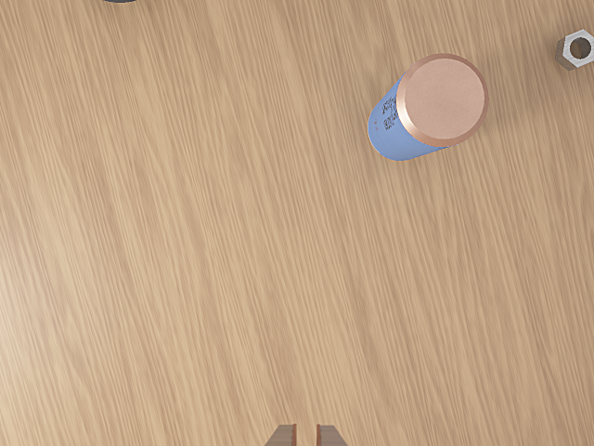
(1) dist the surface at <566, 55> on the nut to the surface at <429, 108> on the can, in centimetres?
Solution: about 19.1 centimeters
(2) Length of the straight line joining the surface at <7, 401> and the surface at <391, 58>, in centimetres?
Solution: about 42.2 centimeters
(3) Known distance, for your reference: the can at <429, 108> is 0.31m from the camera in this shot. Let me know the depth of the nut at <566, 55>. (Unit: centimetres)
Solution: about 42.8 centimeters
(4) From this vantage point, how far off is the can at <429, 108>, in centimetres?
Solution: 31 centimeters
